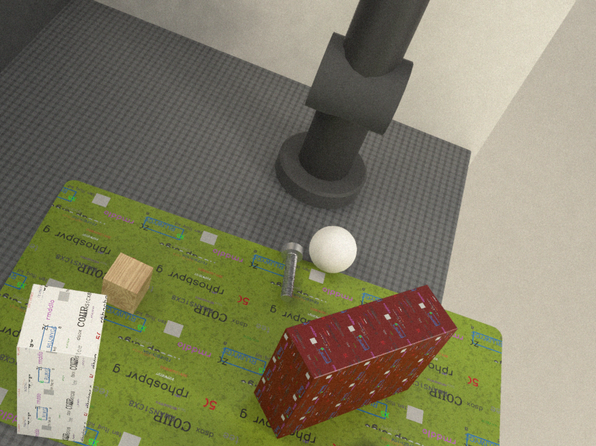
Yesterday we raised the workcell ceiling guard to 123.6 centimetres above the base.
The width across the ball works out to 6.5 centimetres.
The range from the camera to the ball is 104.1 centimetres.
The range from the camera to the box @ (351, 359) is 81.9 centimetres.
